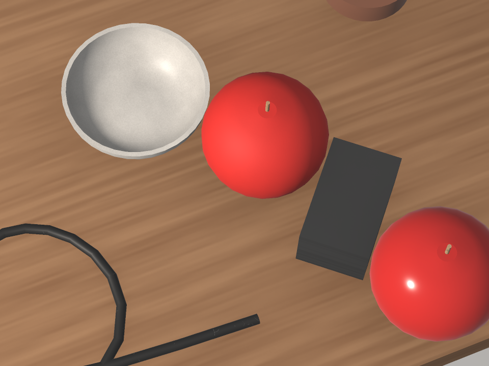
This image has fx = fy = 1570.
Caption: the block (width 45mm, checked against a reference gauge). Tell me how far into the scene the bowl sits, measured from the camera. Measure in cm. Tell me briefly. 104.6 cm from the camera.
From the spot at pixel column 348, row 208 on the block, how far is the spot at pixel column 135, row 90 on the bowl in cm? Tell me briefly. Straight line: 17.2 cm.
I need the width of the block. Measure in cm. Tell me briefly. It's 4.5 cm, as stated.
